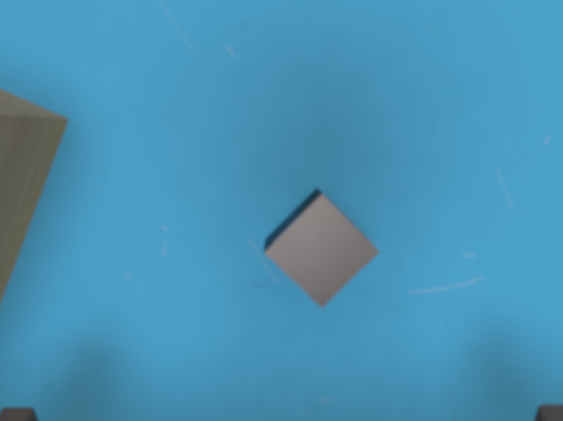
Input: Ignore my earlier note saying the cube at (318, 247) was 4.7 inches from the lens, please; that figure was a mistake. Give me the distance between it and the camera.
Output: Approx. 6.5 inches.
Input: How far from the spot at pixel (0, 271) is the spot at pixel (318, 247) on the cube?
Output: Approx. 3.1 inches.
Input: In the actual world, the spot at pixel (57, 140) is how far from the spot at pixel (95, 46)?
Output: Approx. 1 inch.
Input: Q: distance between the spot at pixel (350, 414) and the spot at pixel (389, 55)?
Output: Approx. 3.9 inches.
